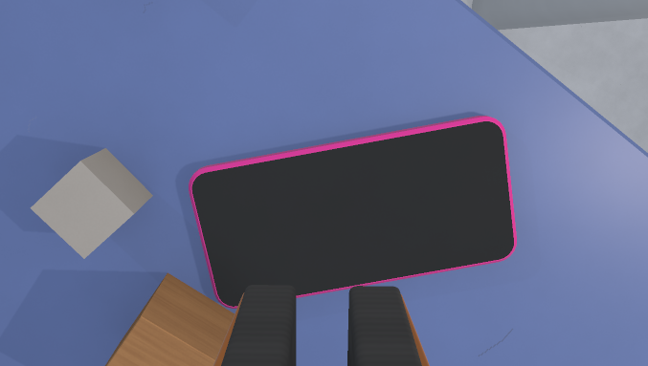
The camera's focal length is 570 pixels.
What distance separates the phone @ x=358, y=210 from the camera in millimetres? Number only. 275
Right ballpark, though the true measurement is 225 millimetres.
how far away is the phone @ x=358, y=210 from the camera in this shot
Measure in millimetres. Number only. 225
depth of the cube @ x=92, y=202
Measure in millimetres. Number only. 202
